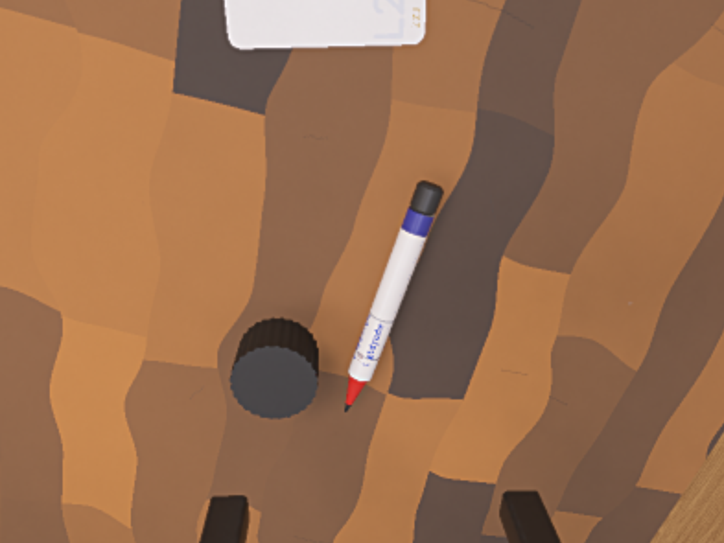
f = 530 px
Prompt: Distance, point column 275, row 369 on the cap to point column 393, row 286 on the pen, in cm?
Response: 4.6 centimetres.

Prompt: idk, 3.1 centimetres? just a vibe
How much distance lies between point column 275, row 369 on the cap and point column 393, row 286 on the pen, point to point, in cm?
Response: 4.6 centimetres.

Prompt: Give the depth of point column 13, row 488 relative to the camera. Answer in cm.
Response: 20.5 centimetres.

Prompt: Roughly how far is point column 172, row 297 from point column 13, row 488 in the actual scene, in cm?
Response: 11.3 centimetres.

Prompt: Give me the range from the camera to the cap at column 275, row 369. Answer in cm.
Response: 16.8 centimetres.

